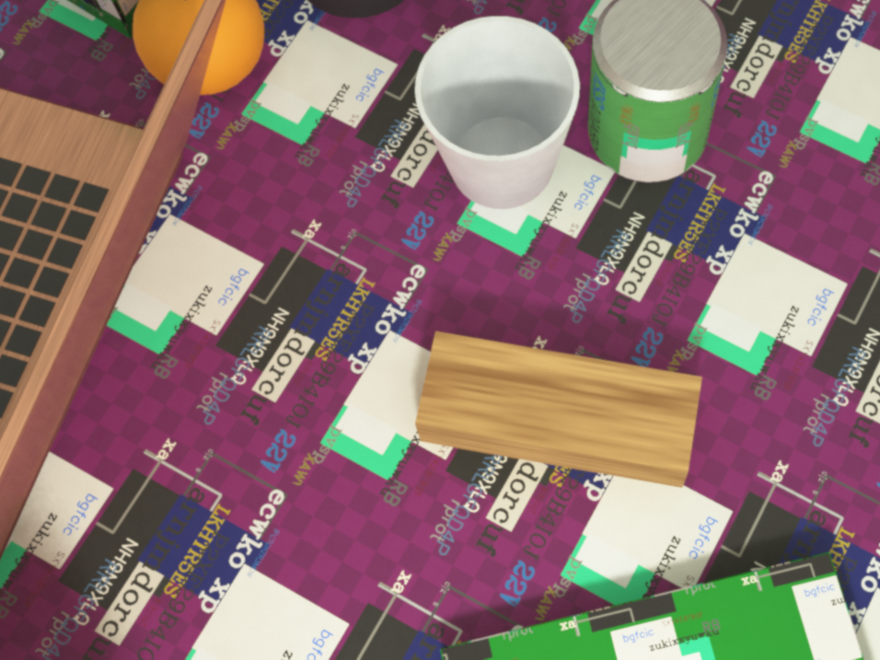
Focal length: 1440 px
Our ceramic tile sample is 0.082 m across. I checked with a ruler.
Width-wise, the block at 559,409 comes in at 0.061 m.
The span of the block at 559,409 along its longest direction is 0.15 m.
